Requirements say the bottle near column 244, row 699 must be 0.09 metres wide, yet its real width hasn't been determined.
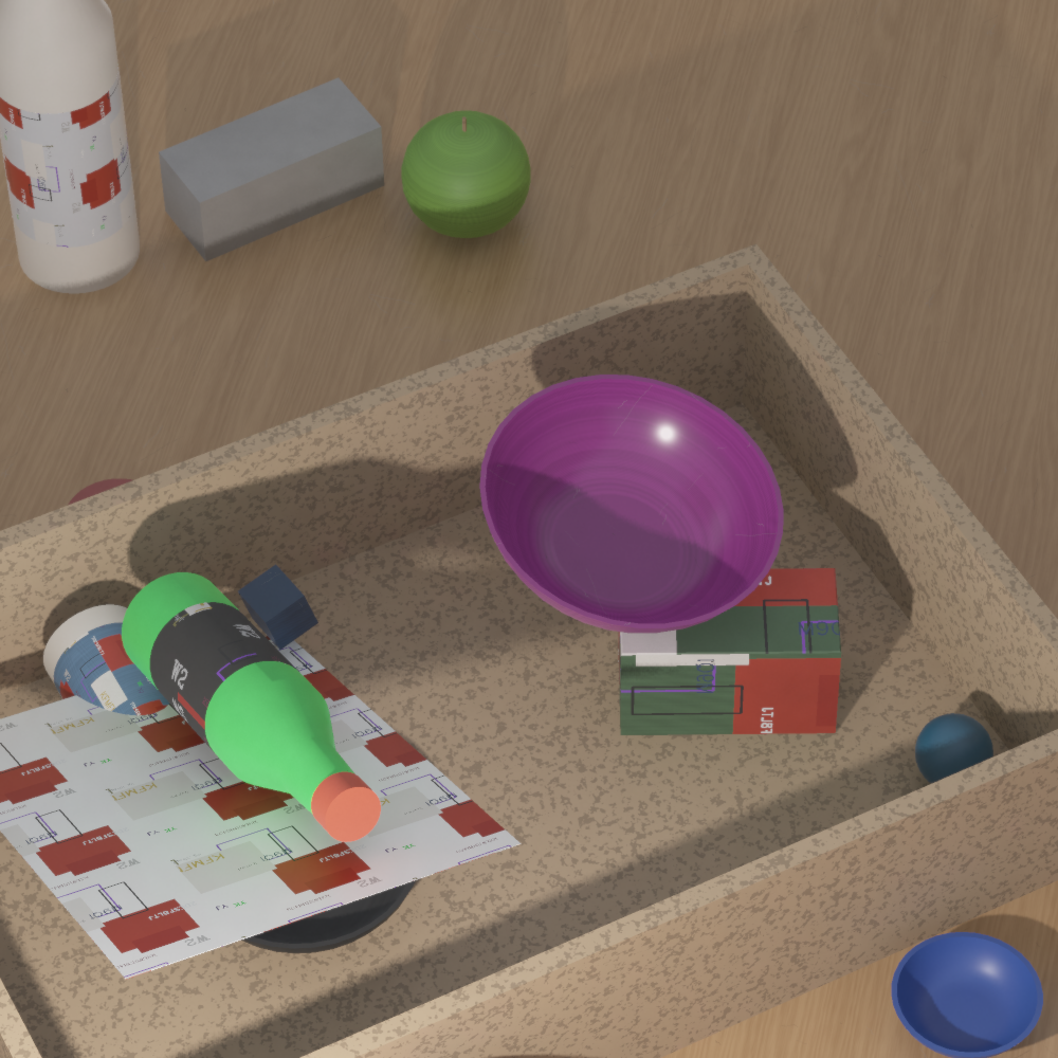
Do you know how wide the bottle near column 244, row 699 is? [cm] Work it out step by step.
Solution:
Distance from the camera: about 199.8 cm
Edge pixels: (213, 750), (297, 670)
Span in pixels = sqrt((297 - 213)^2 + (750 - 670)^2) = 116 px
Focal length: about 3930 px
Real span = distance from the camera * span in pixels / focal length = 199.8 * 116 / 3930 = 5.9 cm
